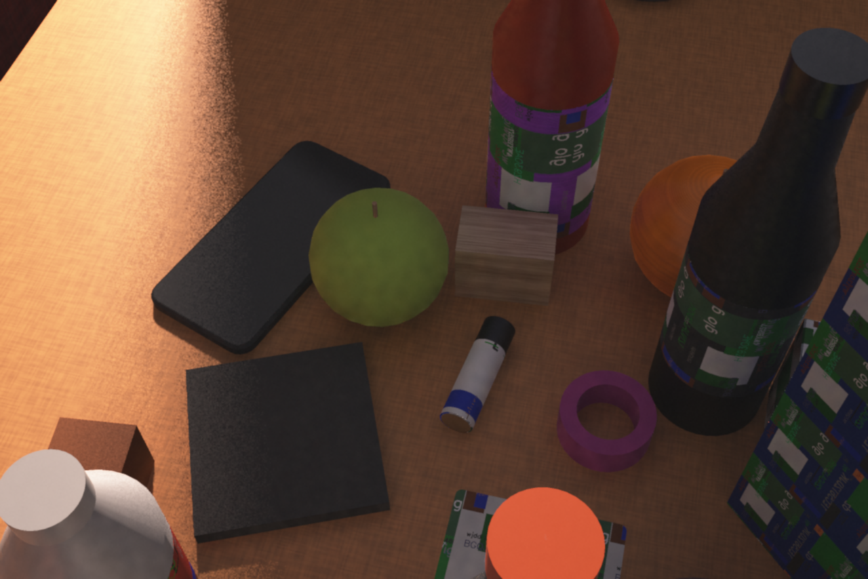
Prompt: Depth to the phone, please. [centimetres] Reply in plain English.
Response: The phone has a depth from the camera of 60.5cm.

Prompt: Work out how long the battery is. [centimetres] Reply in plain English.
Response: The true length of the battery, not its pixel size, is 6.7cm.

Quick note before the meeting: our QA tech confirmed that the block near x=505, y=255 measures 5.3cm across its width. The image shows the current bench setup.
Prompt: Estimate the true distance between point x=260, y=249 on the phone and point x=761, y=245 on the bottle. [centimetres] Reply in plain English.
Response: Straight-line distance, point x=260, y=249 on the phone to point x=761, y=245 on the bottle: 29.7cm.

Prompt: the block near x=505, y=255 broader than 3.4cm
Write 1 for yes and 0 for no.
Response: 1

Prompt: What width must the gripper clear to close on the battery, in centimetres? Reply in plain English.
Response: The battery has a width of 1.8cm.

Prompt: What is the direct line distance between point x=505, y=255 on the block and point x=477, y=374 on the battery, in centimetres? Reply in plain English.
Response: From point x=505, y=255 on the block to point x=477, y=374 on the battery it is 6.6cm.

